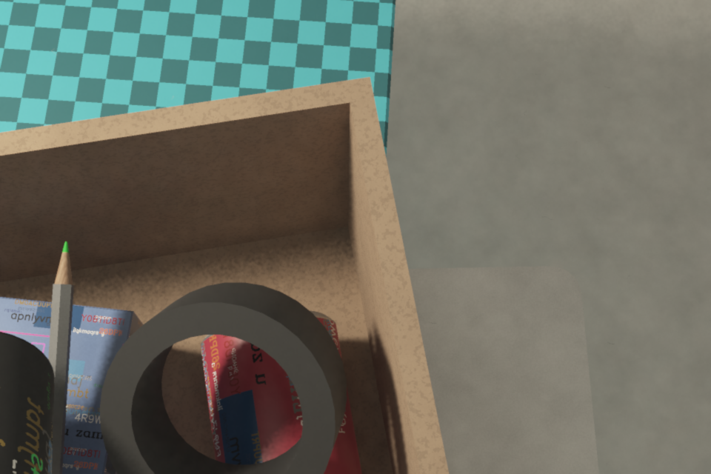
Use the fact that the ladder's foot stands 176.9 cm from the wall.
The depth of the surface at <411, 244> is 127.4 cm.
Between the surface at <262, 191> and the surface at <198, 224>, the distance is 5.2 cm.
